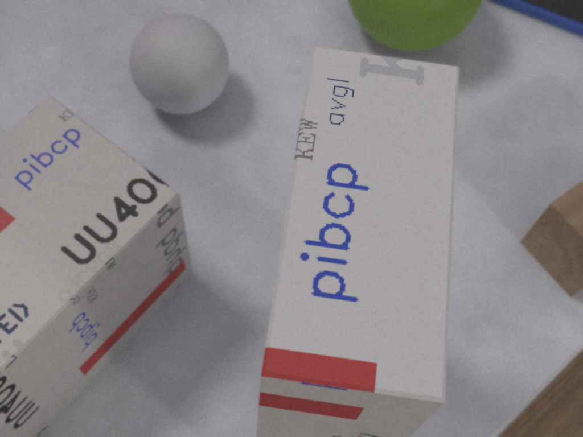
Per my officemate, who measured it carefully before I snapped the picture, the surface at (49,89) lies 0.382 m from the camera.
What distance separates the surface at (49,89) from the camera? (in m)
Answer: 0.382
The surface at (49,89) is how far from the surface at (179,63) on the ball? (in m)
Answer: 0.083
